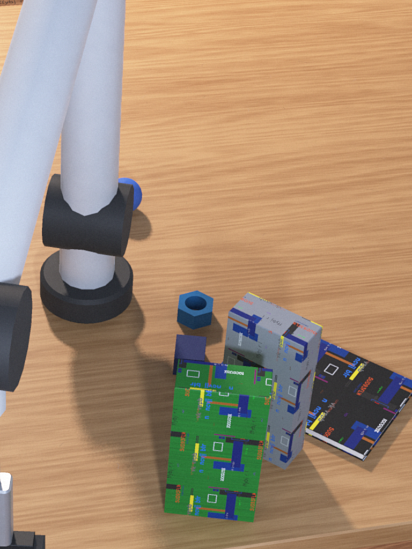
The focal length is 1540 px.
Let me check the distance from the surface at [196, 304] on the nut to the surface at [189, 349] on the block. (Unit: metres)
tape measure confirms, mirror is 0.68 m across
0.09 m
